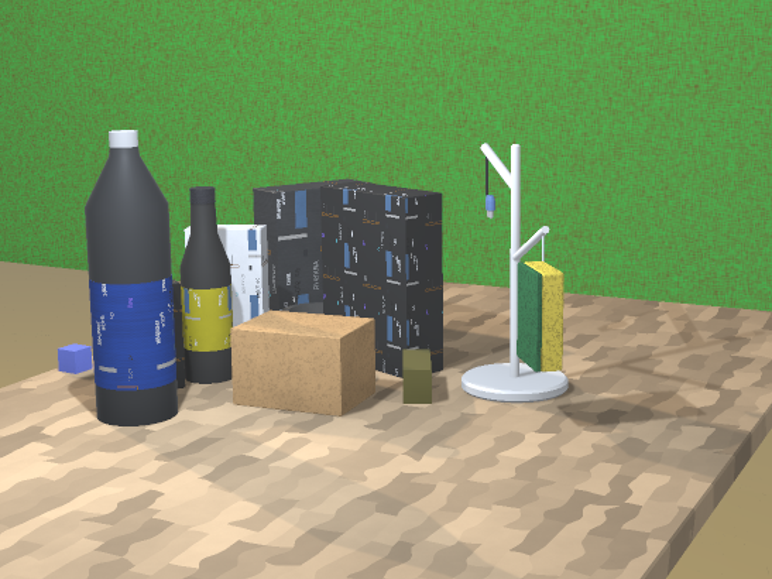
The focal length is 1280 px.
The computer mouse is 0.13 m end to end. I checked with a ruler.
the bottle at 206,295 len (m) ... 0.2
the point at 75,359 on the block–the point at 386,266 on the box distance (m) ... 0.4
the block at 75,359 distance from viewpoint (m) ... 1.6
